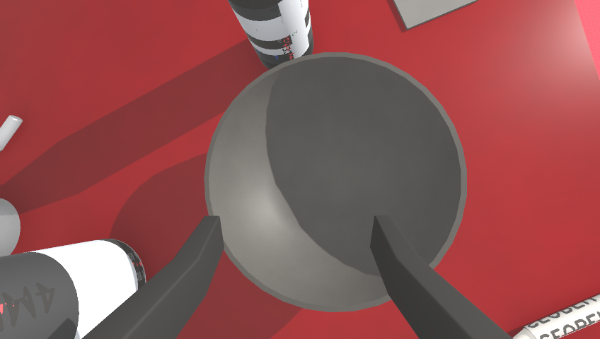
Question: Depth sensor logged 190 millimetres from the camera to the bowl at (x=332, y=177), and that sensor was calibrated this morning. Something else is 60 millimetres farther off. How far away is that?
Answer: 250 millimetres

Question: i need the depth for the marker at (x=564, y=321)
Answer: 155 millimetres

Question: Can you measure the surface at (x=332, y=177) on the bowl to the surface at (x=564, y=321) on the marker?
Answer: 164 millimetres

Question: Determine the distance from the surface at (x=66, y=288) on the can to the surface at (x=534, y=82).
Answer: 328 millimetres

